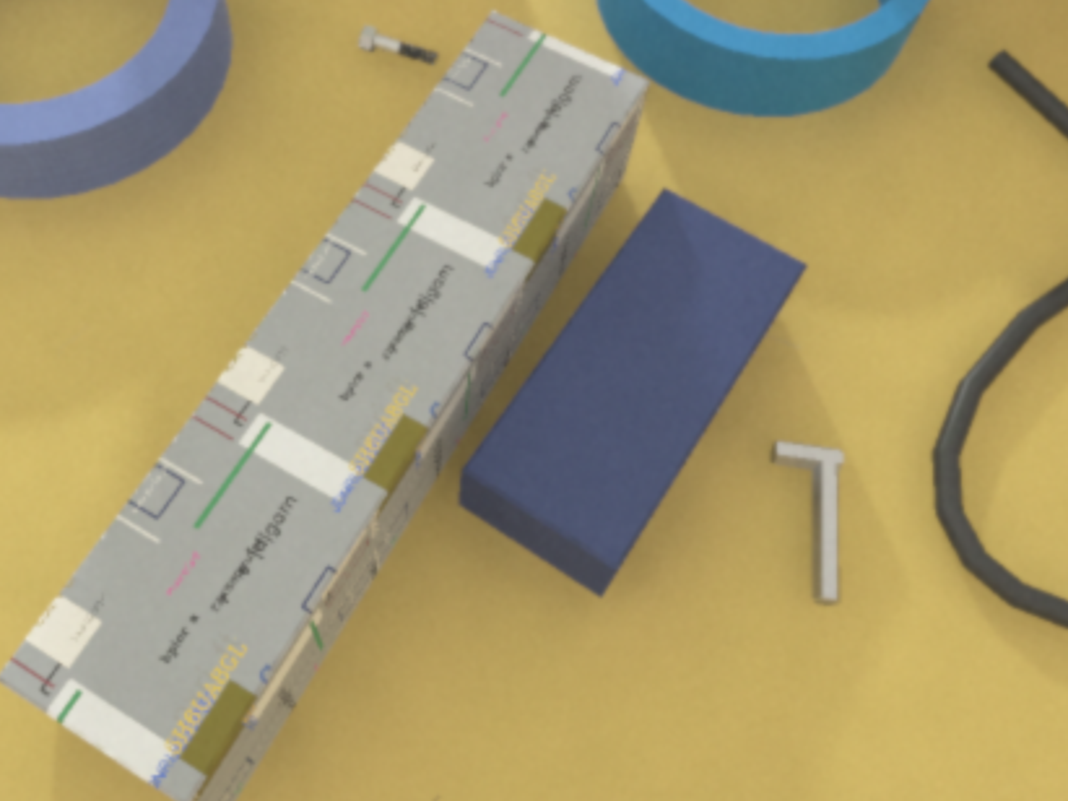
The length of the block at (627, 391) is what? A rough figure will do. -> 0.09 meters
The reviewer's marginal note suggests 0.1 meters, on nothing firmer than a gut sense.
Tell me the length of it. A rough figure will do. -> 0.09 meters
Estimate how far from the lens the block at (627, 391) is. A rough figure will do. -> 0.25 meters
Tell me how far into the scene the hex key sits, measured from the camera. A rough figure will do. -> 0.26 meters
